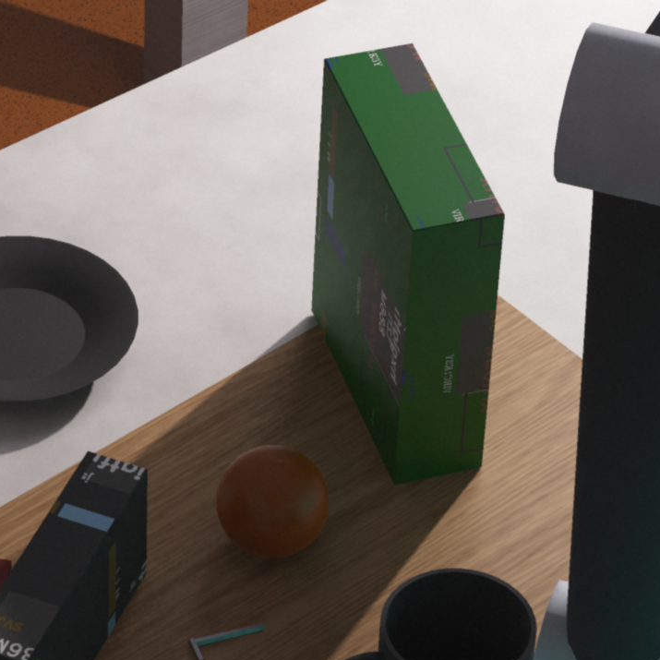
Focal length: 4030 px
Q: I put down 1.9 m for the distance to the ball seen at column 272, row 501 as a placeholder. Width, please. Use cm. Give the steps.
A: Depth ≈ 235.6 cm
Edge pixels: (216, 501), (328, 501)
Size in the image = 328 - 216 = 112 px
Physical size = depth × size in the image / focal length = 235.6 × 112 / 4030 = 6.5 cm
